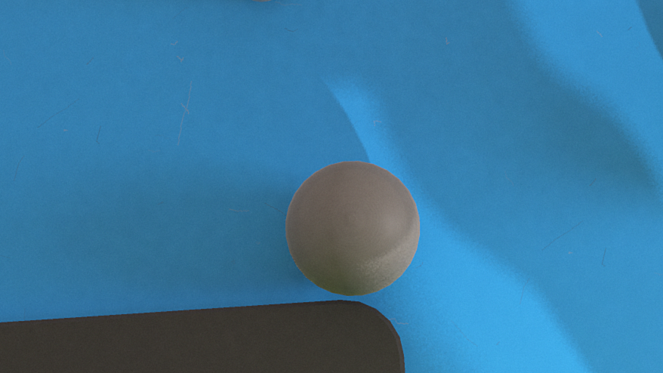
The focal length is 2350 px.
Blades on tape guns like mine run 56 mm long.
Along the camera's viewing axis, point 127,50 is 1029 mm out.
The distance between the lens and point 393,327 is 1000 mm.
